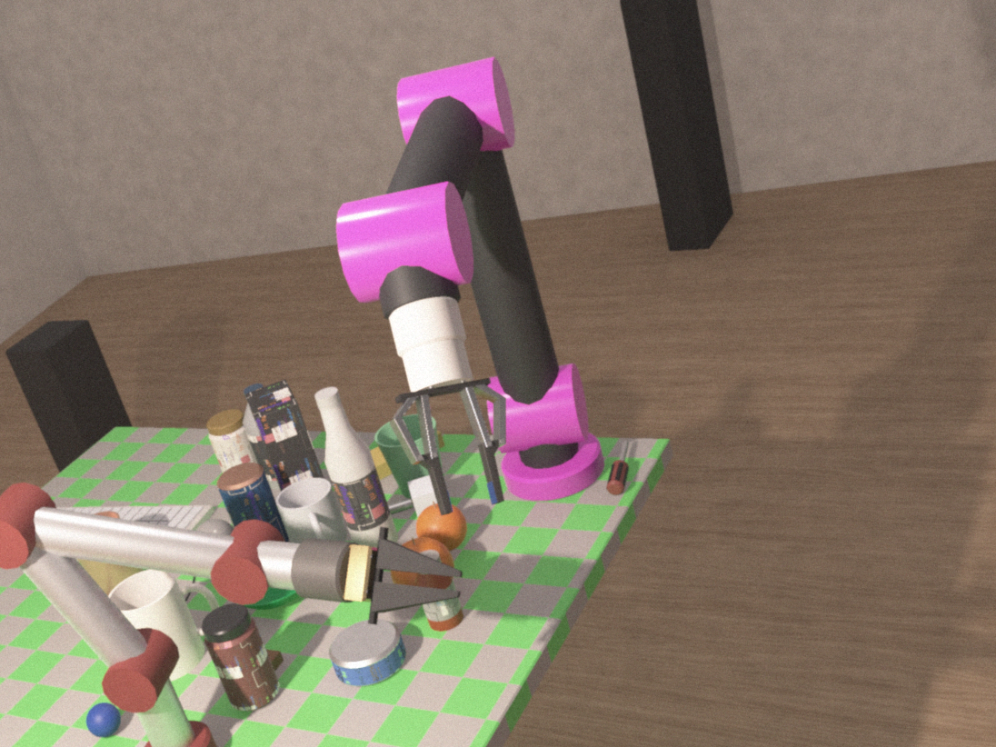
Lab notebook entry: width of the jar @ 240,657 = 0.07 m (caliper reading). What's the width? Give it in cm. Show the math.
Real span = 7.0 cm (given)
So the width is 7.0 cm.
